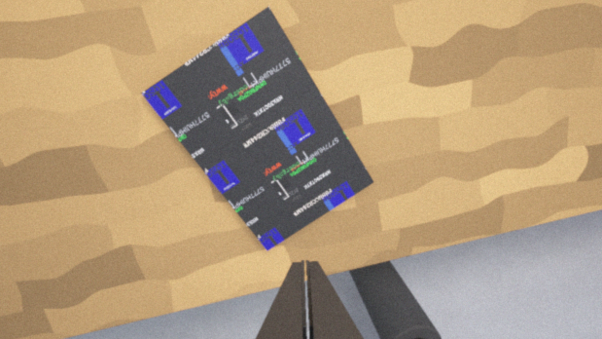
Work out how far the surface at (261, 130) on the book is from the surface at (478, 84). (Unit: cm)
28.8 cm
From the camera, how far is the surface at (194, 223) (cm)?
45.2 cm
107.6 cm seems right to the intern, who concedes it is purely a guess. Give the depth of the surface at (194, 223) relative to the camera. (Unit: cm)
45.2 cm
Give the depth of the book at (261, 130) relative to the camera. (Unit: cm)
41.6 cm
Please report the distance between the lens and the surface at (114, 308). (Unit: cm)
47.3 cm
